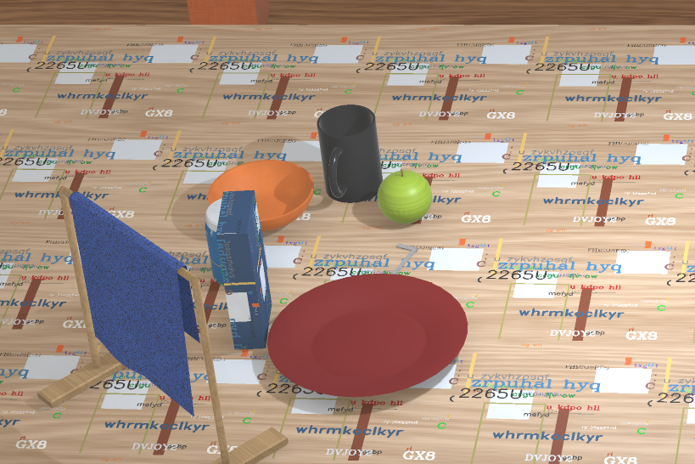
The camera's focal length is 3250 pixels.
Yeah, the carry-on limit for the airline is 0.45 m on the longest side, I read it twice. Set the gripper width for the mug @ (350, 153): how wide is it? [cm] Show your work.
Distance ≈ 418.2 cm
Opposite edges: (321, 157), (379, 150)
Size in pixels = √((379 - 321)² + (157 - 150)²) = 58 px
True size = distance × size in pixels / focal length = 418.2 × 58 / 3250 = 7.5 cm
